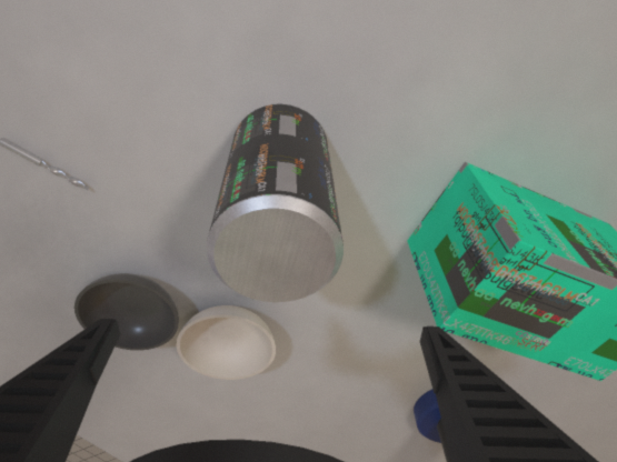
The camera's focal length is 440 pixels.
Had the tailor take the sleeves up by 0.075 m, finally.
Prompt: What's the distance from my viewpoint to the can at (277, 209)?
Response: 0.19 m.

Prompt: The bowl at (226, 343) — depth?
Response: 0.42 m.

